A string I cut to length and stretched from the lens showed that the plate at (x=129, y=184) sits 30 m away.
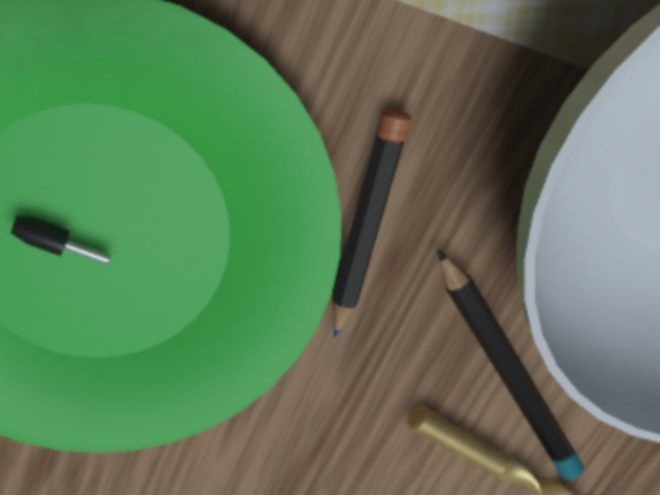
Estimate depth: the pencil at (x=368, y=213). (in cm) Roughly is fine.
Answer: 31 cm
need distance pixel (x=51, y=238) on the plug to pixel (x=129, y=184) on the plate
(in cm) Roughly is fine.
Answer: 4 cm
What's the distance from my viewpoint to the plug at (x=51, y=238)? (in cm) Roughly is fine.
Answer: 29 cm
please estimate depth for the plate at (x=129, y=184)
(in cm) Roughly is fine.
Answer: It looks closer to 30 cm, so I'd double-check that 30 m.
